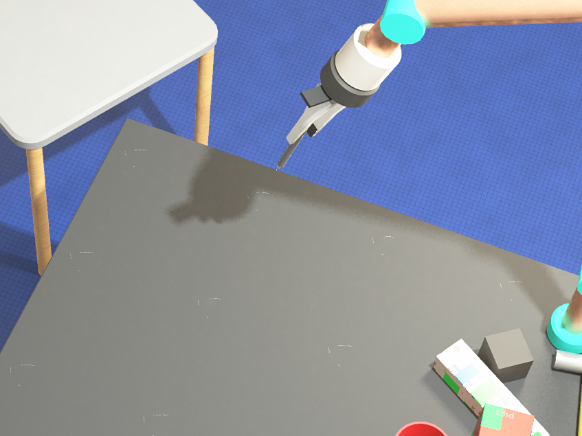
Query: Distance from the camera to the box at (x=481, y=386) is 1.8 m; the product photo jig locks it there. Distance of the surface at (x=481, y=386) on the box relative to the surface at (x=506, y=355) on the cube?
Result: I get 0.05 m.
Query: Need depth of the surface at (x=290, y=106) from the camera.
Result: It's 2.72 m away.
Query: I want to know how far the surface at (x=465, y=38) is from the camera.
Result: That's 2.84 m.
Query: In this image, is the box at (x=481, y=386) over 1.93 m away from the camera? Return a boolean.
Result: false
